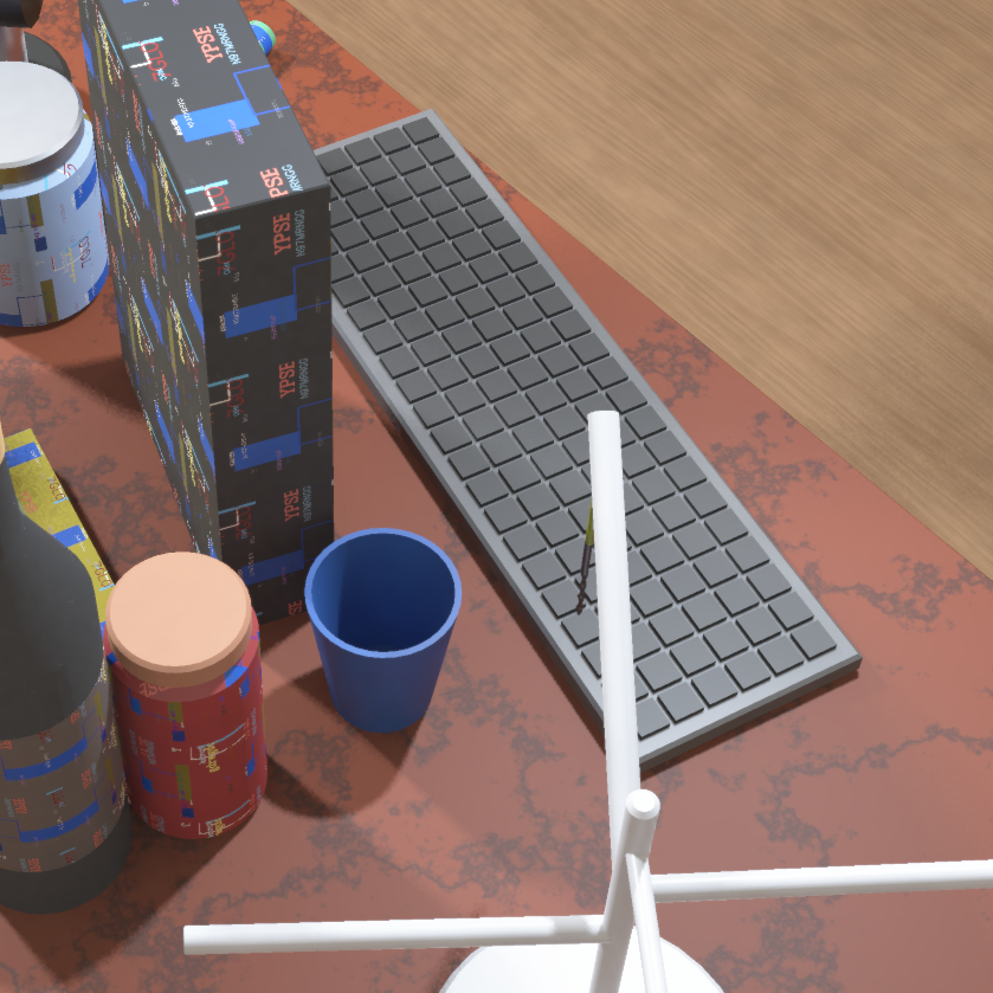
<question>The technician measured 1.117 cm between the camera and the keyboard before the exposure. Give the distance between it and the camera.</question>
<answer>That 1.117 cm doesn't fit this picture. I'd estimate 1.117 meters.</answer>
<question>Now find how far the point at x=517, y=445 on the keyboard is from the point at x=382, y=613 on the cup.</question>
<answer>0.134 meters</answer>
